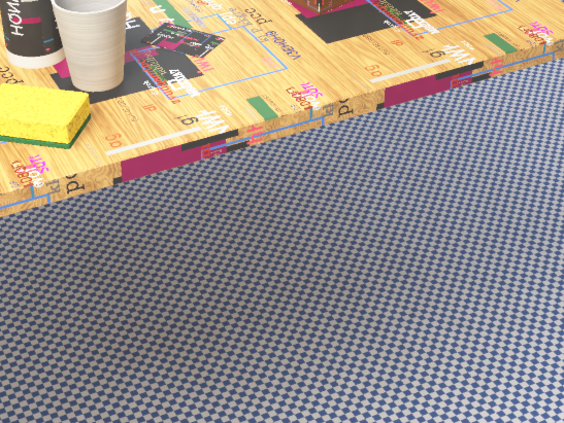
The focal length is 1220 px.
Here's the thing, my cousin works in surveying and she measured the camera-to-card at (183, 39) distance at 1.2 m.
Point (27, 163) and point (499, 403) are 1 m apart.
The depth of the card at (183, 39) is 1.2 m.
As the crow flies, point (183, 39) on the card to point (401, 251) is 0.9 m.
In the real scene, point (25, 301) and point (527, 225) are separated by 0.9 m, point to point.
